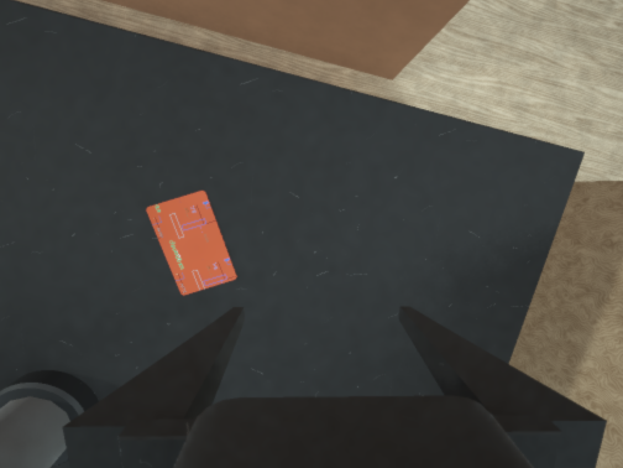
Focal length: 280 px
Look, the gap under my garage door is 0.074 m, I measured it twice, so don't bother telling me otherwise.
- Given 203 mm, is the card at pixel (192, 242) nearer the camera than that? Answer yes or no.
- No
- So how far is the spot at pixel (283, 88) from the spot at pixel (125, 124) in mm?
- About 136 mm
